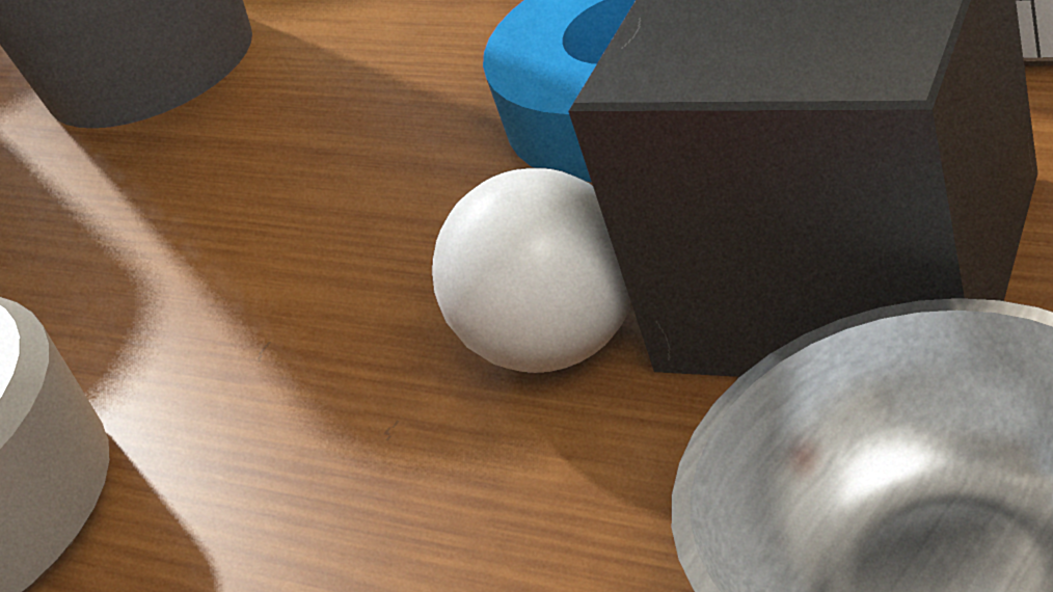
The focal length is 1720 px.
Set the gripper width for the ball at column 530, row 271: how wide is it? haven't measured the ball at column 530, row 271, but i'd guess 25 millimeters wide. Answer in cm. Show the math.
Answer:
Distance ≈ 32.4 cm
Edge pixels: (439, 301), (610, 245)
Size in the image = √((610 - 439)² + (301 - 245)²) = 180 px
Real size = distance · size in the image / focal length = 32.4 · 180 / 1720 = 3.4 cm
